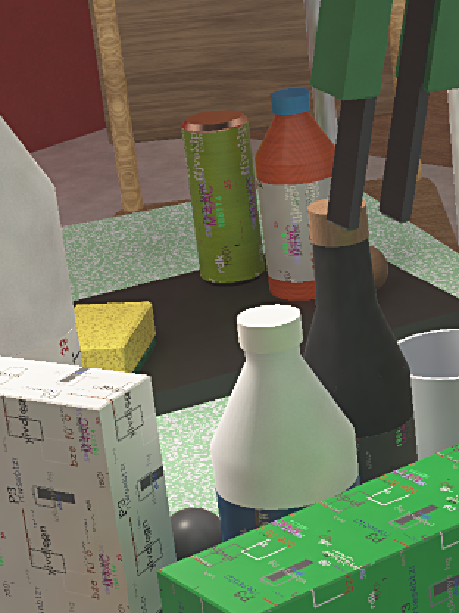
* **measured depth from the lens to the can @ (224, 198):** 148.9 centimeters.
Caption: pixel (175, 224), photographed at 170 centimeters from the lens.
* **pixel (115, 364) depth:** 128.1 centimeters.
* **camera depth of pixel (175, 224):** 170 centimeters.
